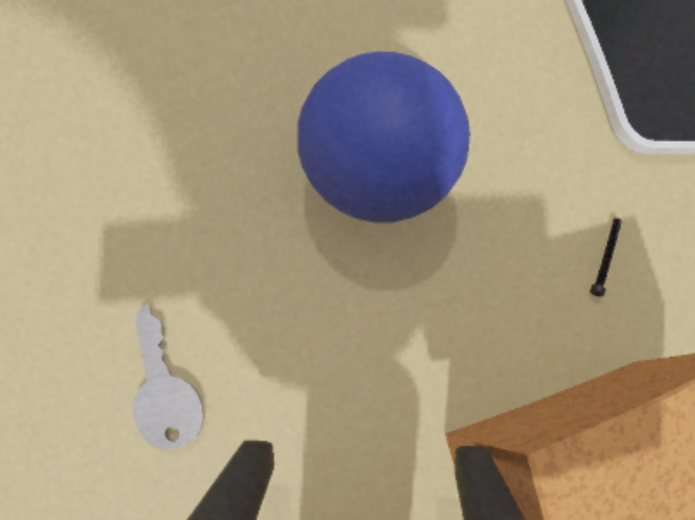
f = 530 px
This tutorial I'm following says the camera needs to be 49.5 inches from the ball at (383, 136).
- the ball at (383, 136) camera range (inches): 4.3
